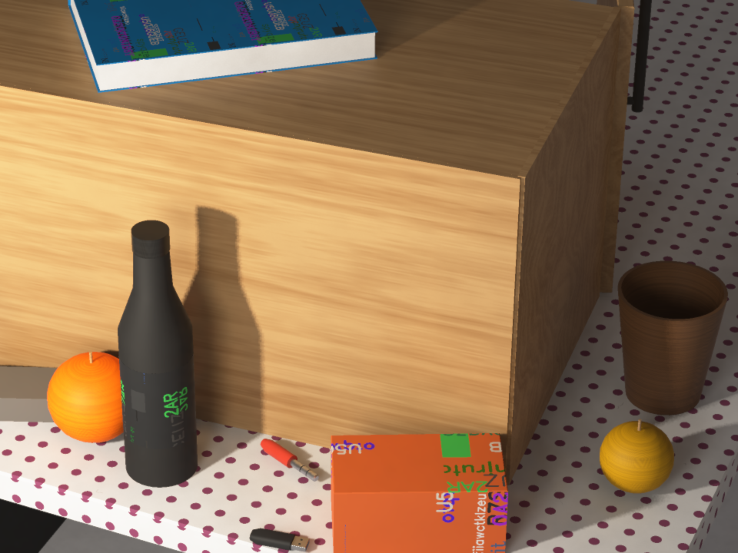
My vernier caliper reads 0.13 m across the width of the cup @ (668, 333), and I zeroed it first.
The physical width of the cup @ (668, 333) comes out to 0.13 m.
